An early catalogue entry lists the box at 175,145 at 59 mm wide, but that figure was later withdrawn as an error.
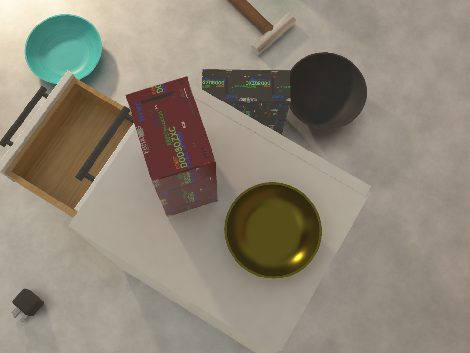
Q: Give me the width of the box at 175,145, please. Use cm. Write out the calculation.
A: Distance from the camera ~ 65.7 cm
Endpoints: (144, 156), (207, 136)
Size in pixels = sqrt((207 - 144)**2 + (156 - 136)**2) = 66 px
Focal length ~ 640 px
True size = distance from the camera * size in pixels / focal length = 65.7 * 66 / 640 = 6.8 cm
